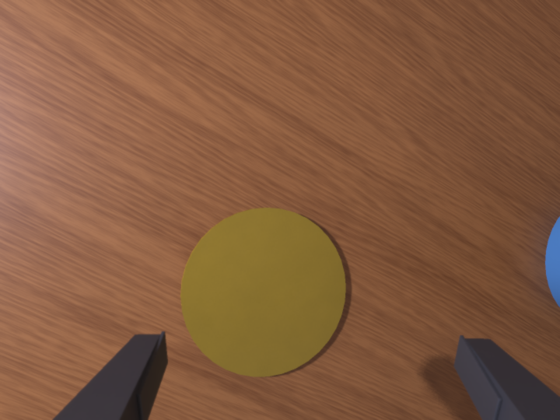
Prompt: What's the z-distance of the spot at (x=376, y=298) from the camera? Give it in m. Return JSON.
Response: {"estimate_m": 0.256}

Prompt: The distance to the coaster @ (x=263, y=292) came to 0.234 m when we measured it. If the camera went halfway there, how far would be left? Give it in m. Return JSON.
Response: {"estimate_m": 0.117}

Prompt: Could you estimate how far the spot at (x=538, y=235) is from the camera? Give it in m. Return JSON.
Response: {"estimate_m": 0.286}

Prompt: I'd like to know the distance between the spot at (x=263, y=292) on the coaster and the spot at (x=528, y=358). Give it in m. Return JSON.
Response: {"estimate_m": 0.185}

